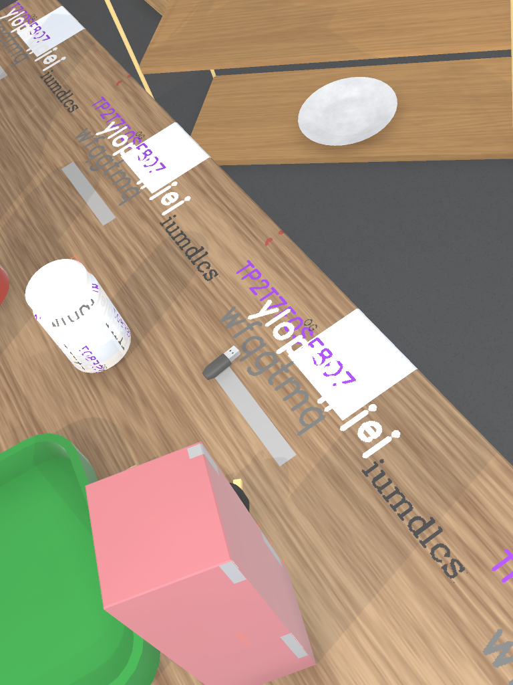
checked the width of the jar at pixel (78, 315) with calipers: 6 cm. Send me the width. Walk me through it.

Real size ≈ 6.0 cm (from the question)
Answer: 6.0 cm
